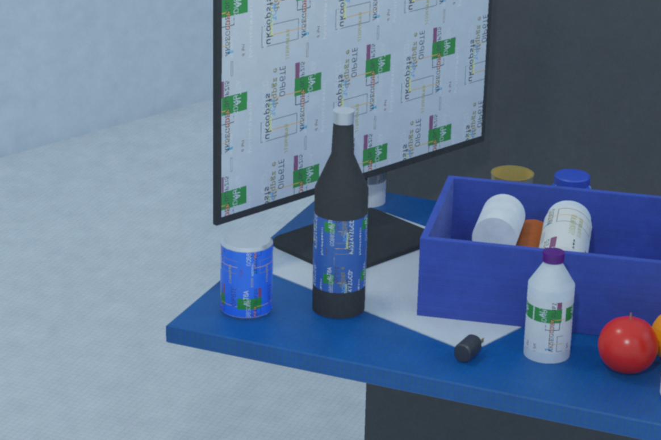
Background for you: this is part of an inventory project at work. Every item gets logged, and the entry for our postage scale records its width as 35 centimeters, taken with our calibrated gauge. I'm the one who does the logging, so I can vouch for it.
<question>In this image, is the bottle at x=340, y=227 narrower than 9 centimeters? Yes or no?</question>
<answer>yes</answer>
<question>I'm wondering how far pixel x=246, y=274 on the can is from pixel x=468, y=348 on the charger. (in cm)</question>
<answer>33</answer>
